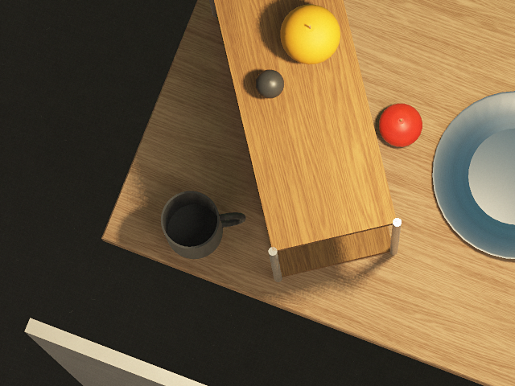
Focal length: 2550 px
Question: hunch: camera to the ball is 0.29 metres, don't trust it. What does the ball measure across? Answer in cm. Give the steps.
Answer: Depth ≈ 345.9 cm
Edges: (255, 84), (283, 84)
Size in the image = 283 - 255 = 28 px
Physical size = depth * size in the image / focal length = 345.9 * 28 / 2550 = 3.8 cm
